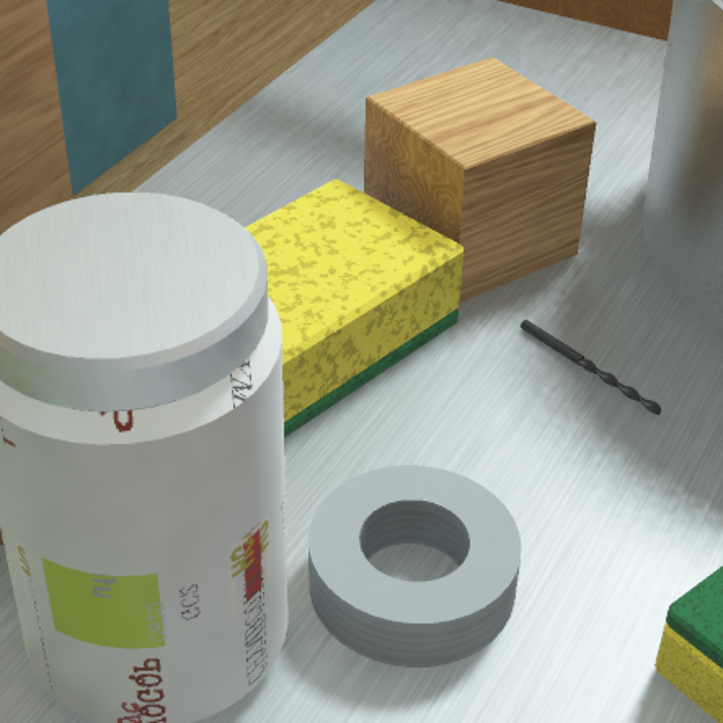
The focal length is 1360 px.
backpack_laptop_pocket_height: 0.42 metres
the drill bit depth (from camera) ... 0.48 metres.
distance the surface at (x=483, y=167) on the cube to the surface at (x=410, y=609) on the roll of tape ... 0.173 metres.
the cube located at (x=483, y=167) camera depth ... 0.478 metres.
